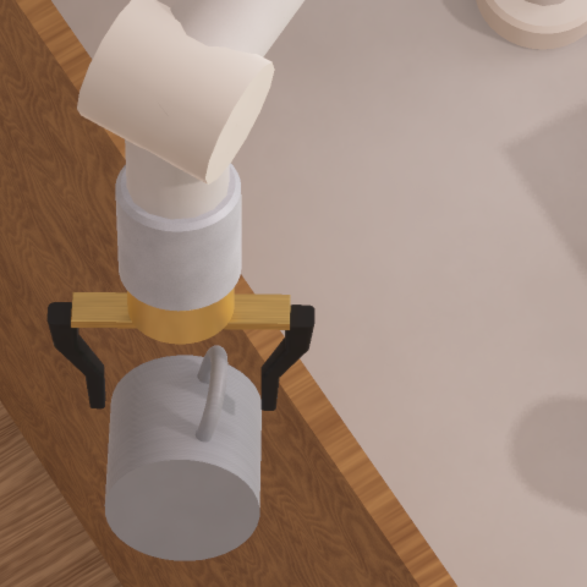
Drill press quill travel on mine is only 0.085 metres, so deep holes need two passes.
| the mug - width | 0.09 metres |
